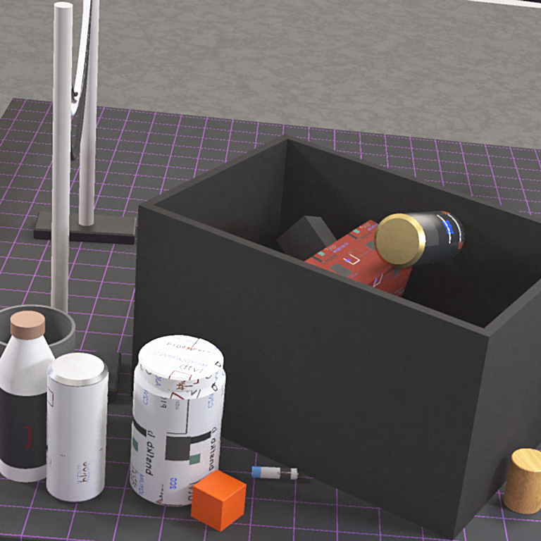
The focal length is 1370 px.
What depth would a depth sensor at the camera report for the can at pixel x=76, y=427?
Around 122 cm.

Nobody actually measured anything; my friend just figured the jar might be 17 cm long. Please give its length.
Around 16 cm.

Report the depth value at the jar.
Around 122 cm.

